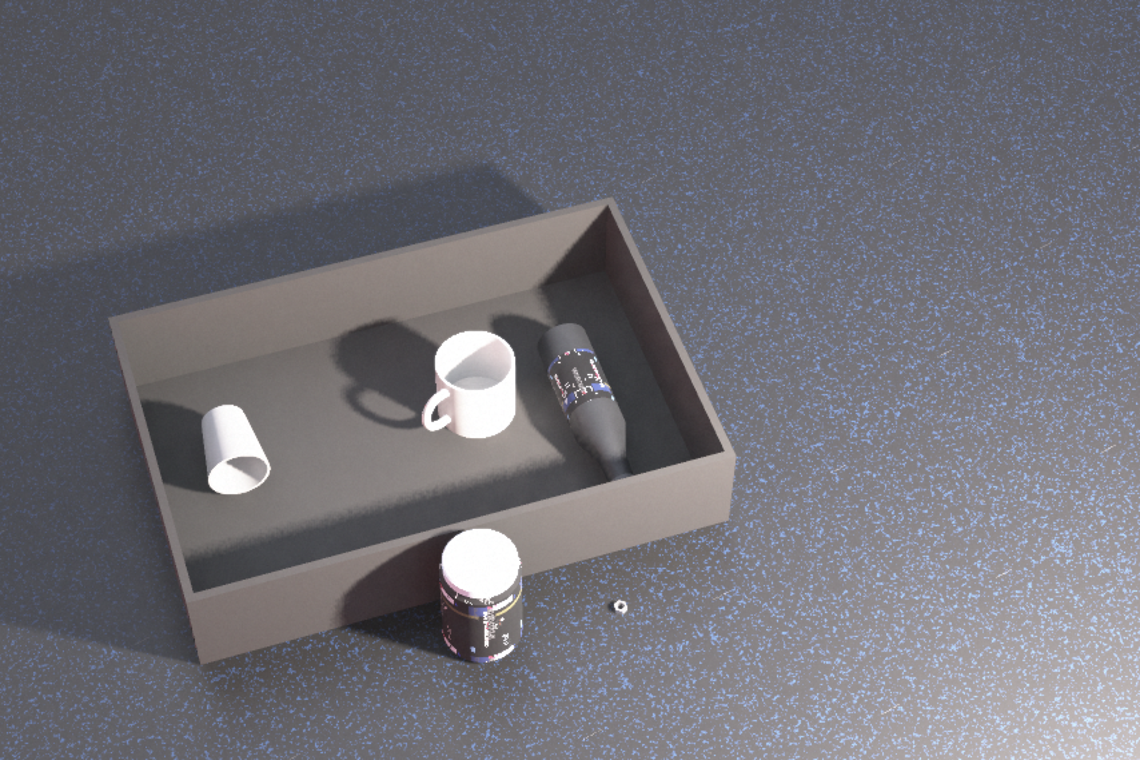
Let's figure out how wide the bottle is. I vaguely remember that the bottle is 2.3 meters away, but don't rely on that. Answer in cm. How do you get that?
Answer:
Depth ≈ 247.8 cm
Endpoints: (565, 413), (612, 393)
Size in pixels = √((612 - 565)² + (413 - 393)²) = 51 px
Focal length ≈ 2190 px
Actual size = depth × size in pixels / focal length = 247.8 × 51 / 2190 = 5.8 cm
